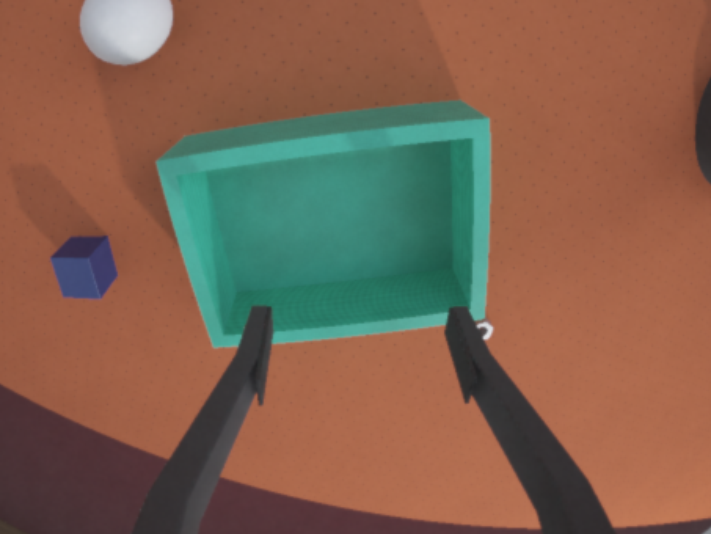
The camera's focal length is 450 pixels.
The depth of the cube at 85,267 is 20 cm.
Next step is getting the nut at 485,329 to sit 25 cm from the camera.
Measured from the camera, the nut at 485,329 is 26 cm away.
